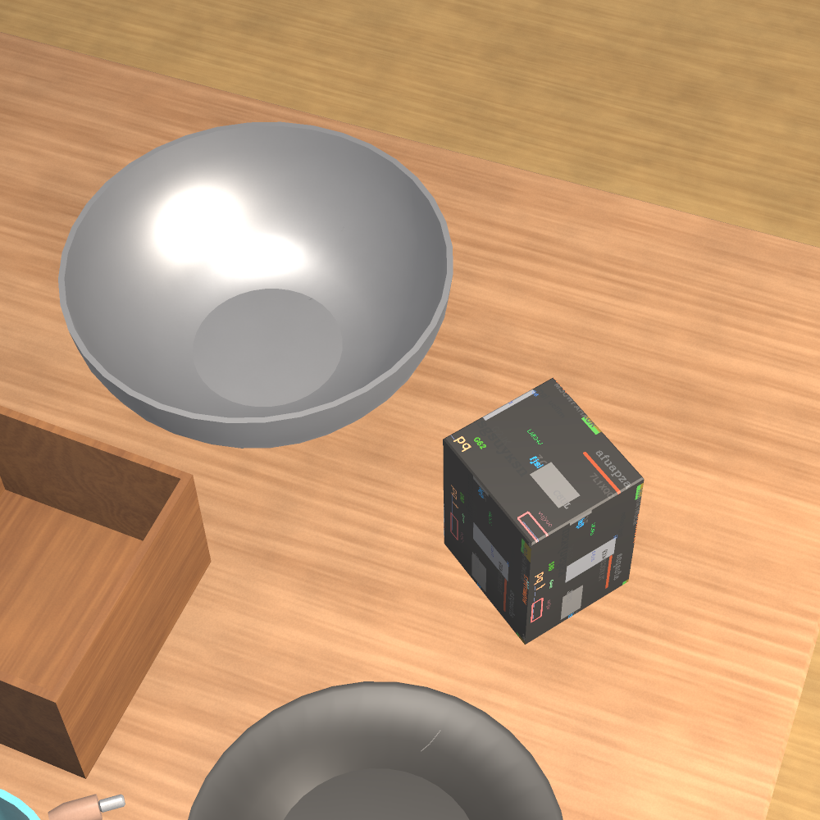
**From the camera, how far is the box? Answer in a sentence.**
The camera is separated from the box by 75.7 cm.

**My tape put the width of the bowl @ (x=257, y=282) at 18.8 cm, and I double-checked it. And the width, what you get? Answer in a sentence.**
The width of the bowl @ (x=257, y=282) is 18.8 cm.

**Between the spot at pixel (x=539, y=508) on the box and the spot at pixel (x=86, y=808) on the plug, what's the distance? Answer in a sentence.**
The distance from the spot at pixel (x=539, y=508) on the box to the spot at pixel (x=86, y=808) on the plug is 23.2 cm.

